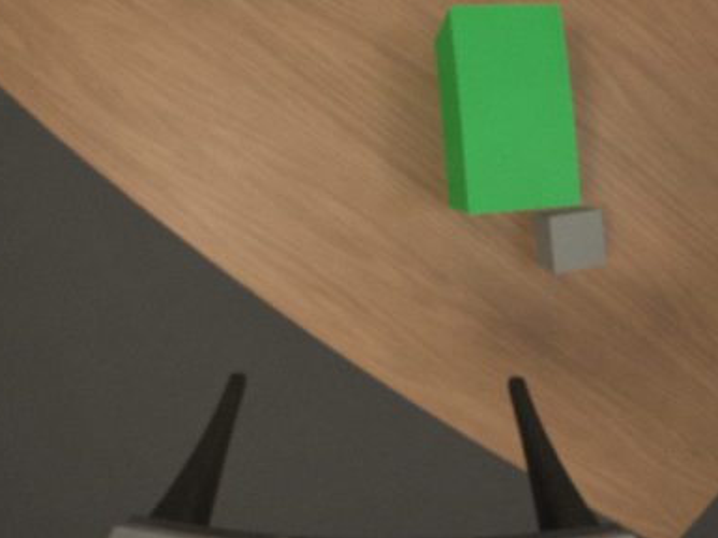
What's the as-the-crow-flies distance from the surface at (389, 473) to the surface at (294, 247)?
It's about 41.8 inches.

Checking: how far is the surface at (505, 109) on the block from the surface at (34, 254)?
Just about 50.9 inches.

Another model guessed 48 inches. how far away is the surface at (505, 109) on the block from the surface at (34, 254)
About 50.9 inches.

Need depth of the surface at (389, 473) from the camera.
Somewhere near 49 inches.

